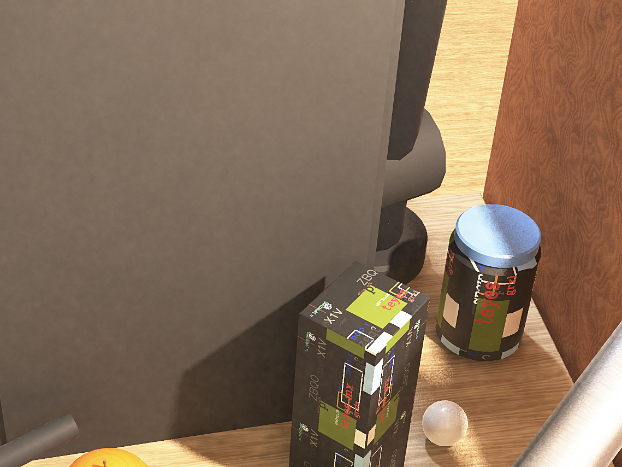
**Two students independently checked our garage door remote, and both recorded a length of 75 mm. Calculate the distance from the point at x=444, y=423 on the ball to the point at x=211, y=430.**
I'd say 204 mm.

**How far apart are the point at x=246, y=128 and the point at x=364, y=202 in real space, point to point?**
I get 125 mm.

